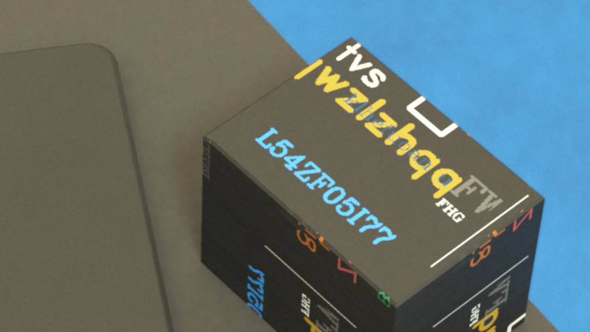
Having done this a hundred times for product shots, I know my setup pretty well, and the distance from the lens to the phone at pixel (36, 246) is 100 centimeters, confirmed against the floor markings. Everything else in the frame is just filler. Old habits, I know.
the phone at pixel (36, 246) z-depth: 100 centimeters.
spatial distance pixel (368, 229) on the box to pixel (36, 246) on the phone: 13 centimeters.
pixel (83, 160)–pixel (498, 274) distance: 16 centimeters.
